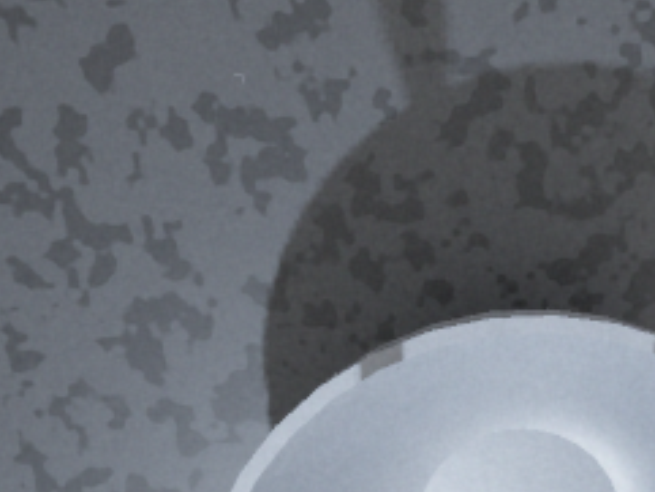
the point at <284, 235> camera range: 21.7 centimetres.
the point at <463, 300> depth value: 21.3 centimetres.
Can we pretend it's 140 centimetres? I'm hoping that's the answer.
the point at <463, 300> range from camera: 21.3 centimetres.
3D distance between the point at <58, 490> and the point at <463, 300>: 10.5 centimetres.
